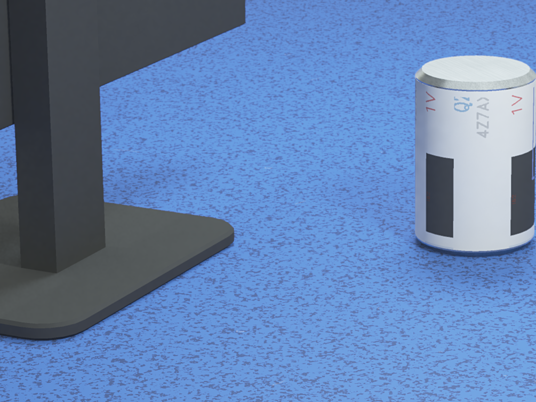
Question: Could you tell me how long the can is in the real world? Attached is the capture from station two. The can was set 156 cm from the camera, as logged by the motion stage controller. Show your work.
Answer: Depth: about 156.0 cm (given)
Opposite edges: (475, 55), (475, 256)
Span in pixels = 256 - 55 = 201 px
Focal length: about 2550 px
True span = depth * span in pixels / focal length = 156.0 * 201 / 2550 = 12.3 cm
